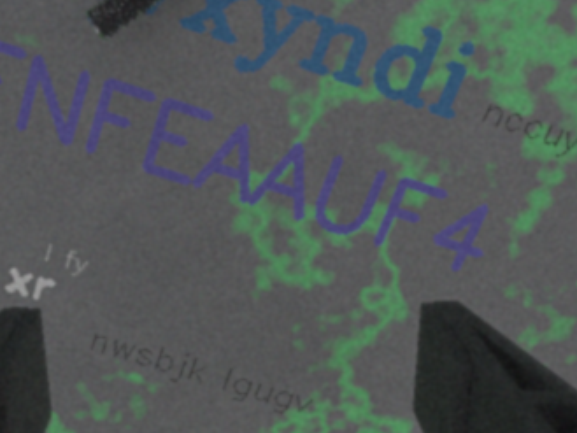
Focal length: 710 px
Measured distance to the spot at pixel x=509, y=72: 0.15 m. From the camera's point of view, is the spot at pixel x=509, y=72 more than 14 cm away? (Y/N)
Y

